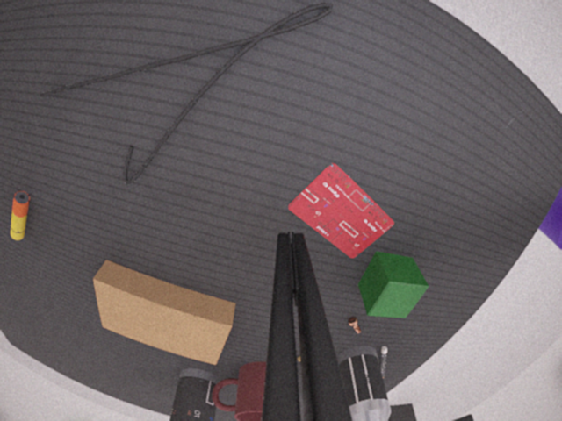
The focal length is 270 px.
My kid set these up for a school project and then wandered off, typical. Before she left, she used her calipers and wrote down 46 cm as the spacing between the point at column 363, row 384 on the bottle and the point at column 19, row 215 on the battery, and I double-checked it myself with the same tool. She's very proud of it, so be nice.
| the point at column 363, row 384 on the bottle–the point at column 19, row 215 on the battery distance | 46 cm |
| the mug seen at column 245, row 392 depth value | 30.9 cm |
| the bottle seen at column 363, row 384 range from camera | 27.9 cm |
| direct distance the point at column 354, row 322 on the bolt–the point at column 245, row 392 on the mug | 17.9 cm |
